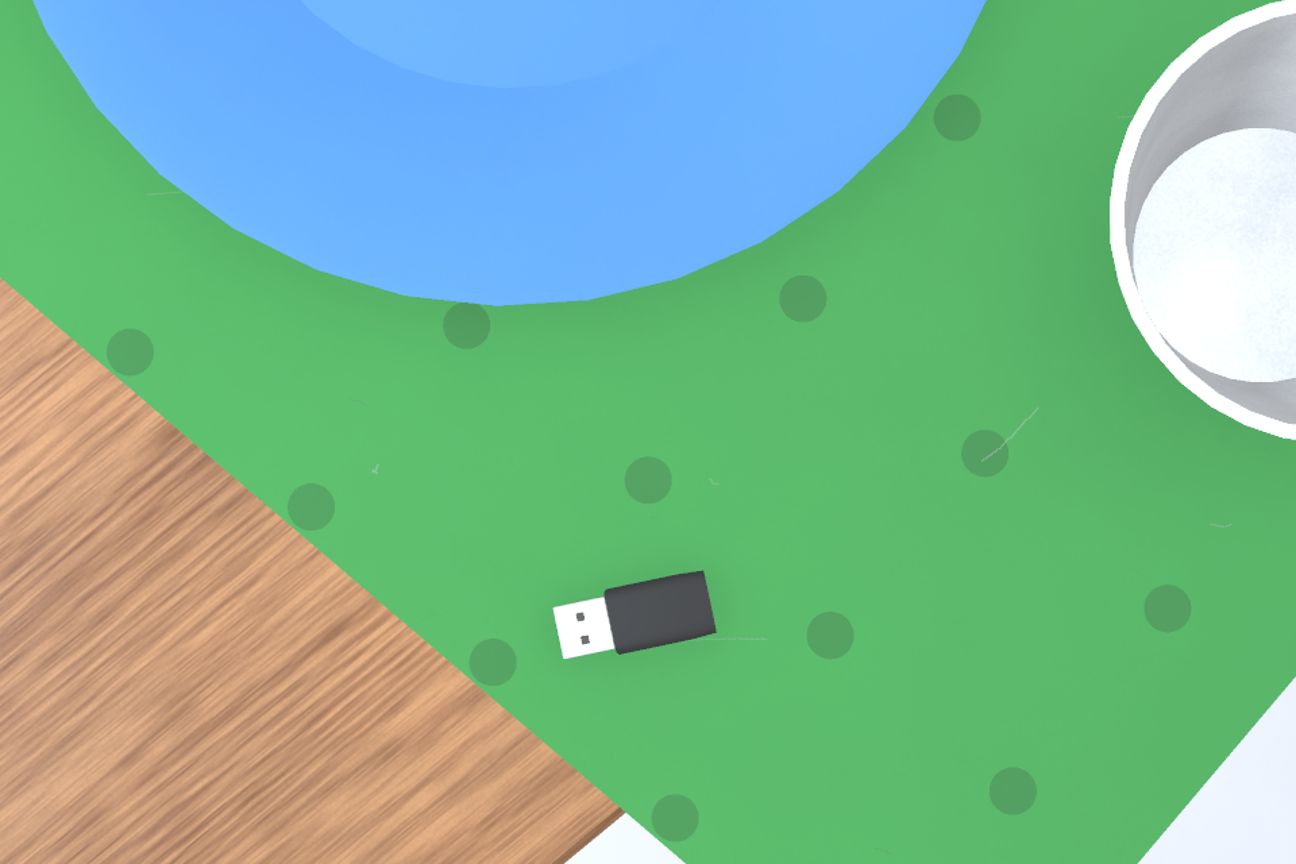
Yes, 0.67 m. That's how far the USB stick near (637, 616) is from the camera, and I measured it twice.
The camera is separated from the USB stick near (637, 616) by 0.67 m.
